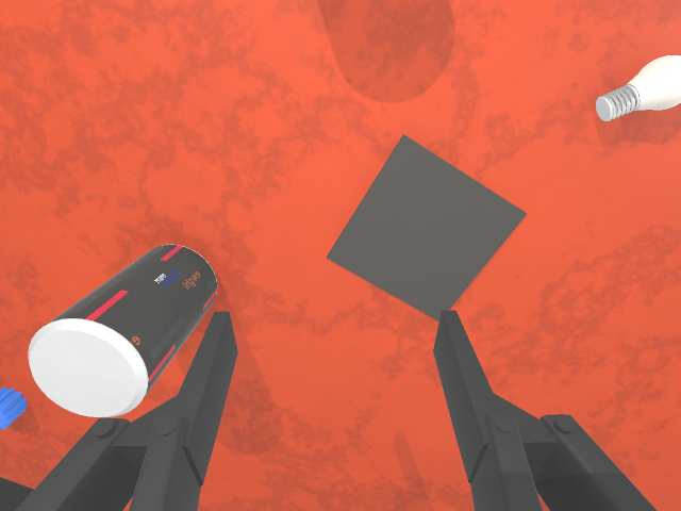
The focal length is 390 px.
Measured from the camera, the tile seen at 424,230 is 0.3 m away.
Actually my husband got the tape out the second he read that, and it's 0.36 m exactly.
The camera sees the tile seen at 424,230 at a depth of 0.36 m.
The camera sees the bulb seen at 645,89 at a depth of 0.29 m.
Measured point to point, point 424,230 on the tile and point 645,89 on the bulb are 0.19 m apart.
